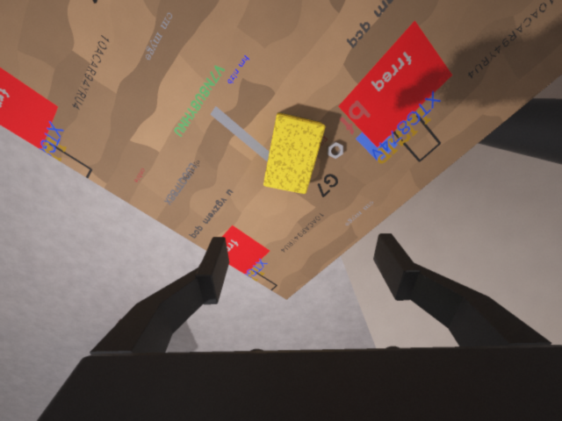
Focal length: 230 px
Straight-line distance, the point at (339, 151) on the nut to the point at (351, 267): 61.8 cm.
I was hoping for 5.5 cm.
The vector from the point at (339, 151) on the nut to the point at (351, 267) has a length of 61.8 cm.
